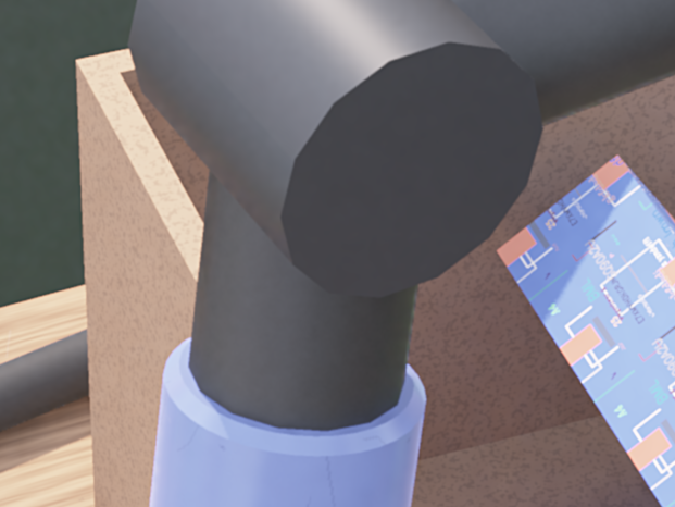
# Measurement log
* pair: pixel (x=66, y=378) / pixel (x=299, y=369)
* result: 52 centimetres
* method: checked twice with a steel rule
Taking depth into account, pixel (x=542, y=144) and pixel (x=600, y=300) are 7 centimetres apart.
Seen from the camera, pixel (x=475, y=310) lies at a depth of 107 centimetres.
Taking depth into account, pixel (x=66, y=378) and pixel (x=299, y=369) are 52 centimetres apart.
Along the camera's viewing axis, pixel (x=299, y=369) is 59 centimetres out.
